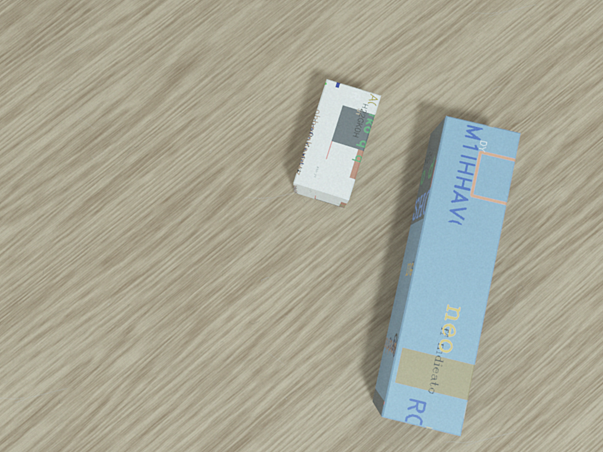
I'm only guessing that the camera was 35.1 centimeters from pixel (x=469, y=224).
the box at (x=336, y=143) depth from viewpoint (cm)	30.7
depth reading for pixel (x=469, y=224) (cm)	29.7
